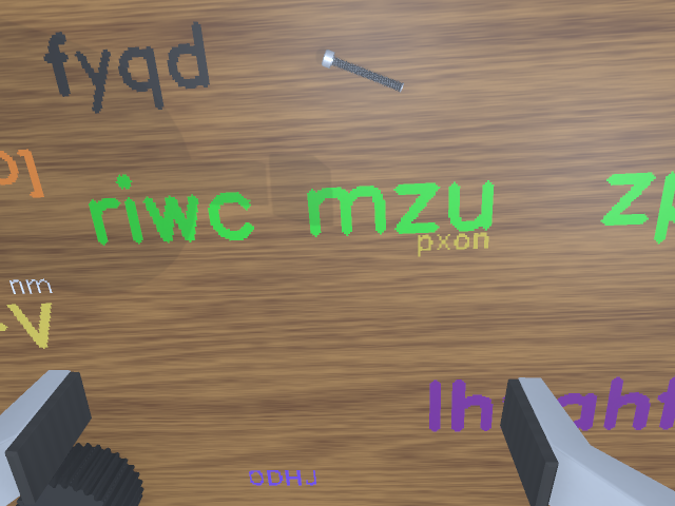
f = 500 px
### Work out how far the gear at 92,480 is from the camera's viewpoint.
193 mm

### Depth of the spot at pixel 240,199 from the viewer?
163 mm

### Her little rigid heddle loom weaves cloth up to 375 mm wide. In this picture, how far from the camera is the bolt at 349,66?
142 mm

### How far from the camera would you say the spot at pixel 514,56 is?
142 mm

